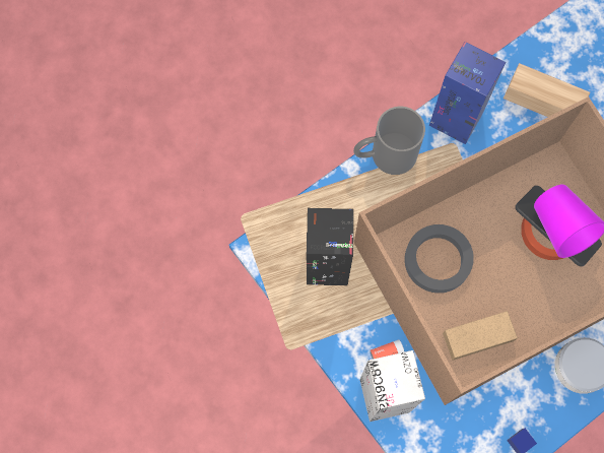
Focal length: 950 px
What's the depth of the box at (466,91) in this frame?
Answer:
1.45 meters
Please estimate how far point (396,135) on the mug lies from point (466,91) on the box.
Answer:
0.2 meters
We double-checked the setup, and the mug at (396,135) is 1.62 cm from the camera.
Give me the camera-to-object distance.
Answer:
1.62 cm can't be right. It looks like about 1.62 meters.
